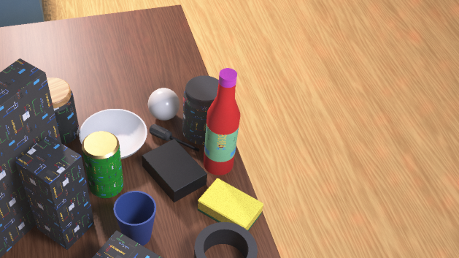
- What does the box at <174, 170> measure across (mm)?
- 114 millimeters.
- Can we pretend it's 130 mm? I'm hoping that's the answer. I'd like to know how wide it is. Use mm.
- 114 millimeters.
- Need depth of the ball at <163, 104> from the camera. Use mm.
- 1130 millimeters.
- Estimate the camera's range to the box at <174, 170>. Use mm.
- 1055 millimeters.
